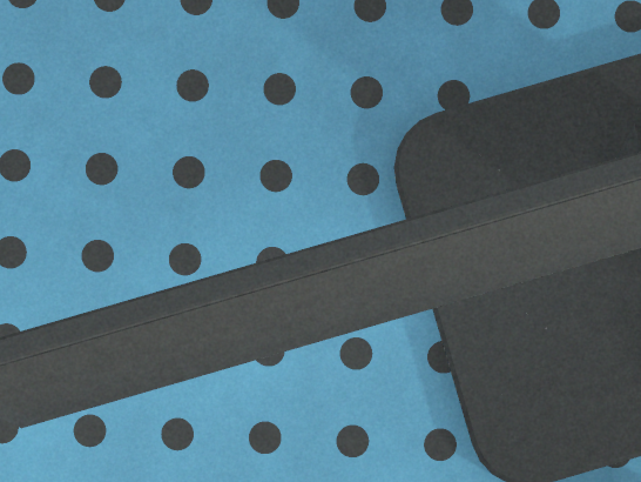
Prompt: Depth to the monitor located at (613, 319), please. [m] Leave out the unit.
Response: 1.79

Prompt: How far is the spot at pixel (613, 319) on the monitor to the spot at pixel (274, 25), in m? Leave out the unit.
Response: 0.2

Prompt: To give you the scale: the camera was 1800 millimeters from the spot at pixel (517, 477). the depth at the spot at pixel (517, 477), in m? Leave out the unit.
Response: 1.8

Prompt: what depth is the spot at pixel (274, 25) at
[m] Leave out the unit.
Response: 1.83

